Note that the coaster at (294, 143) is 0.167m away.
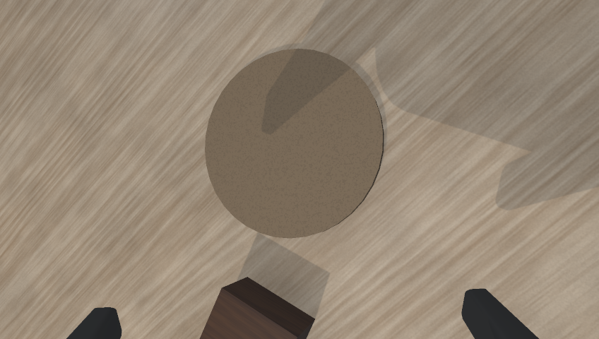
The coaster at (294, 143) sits 0.167m from the camera.
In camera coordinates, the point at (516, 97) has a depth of 0.142m.
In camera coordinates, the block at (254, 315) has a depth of 0.147m.
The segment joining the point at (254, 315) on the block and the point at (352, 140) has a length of 0.082m.
